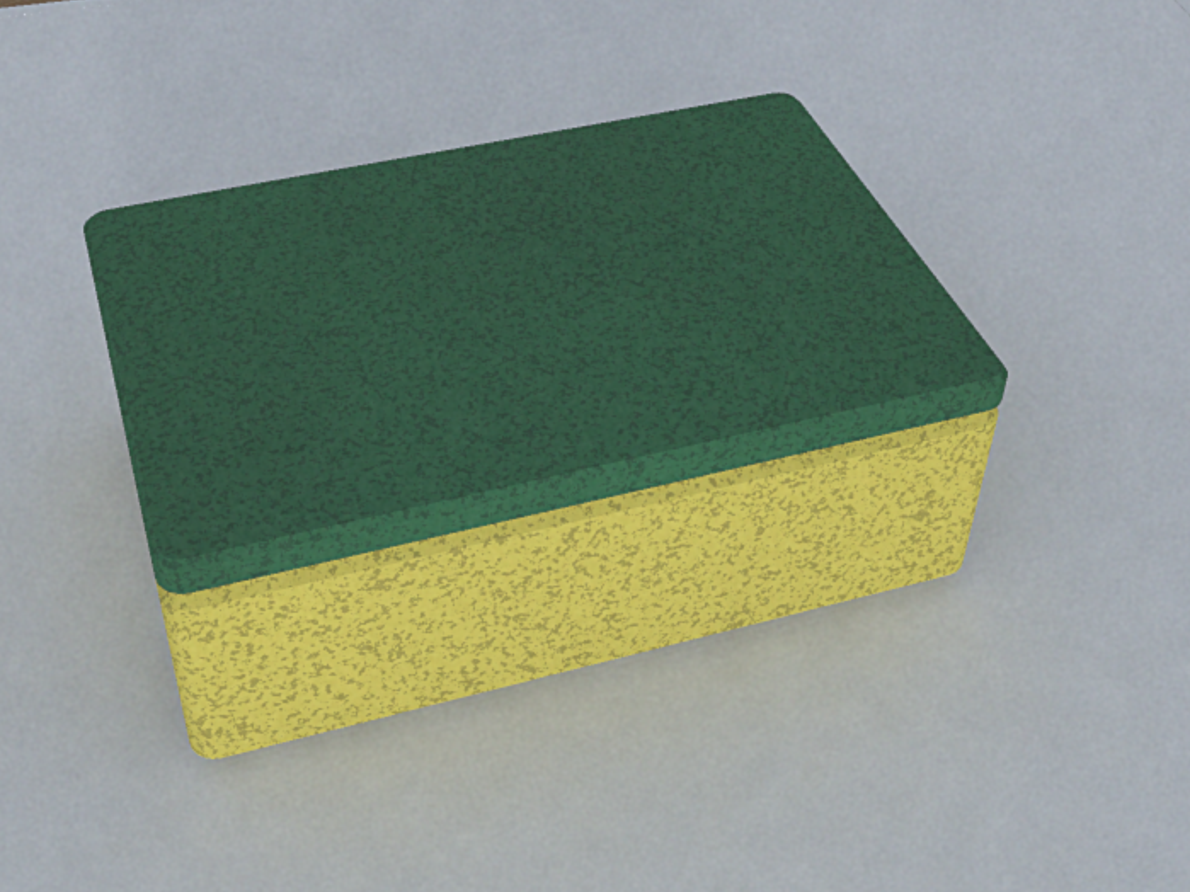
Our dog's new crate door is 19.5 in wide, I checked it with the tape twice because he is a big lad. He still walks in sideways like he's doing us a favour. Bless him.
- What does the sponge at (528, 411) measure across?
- 4.4 in.
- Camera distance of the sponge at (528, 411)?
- 9 in.
